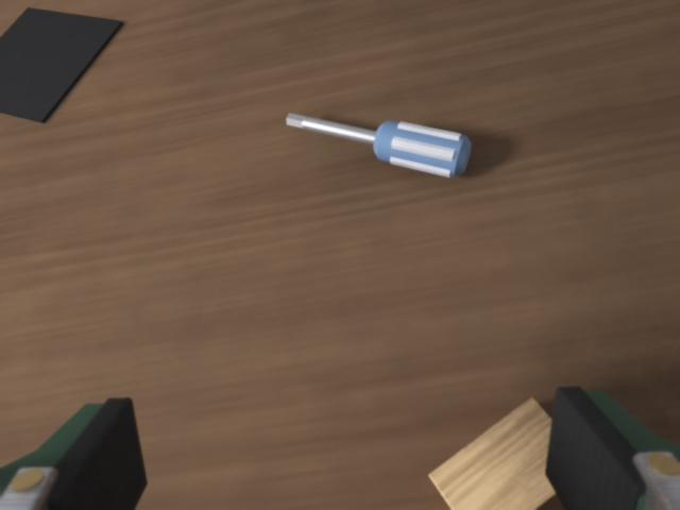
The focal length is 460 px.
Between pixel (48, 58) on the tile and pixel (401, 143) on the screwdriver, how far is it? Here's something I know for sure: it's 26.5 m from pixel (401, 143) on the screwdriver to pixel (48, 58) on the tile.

I think there's been a mix-up: it looks like 26.5 centimeters, not 26.5 m.

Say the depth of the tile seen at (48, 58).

31.9 centimeters

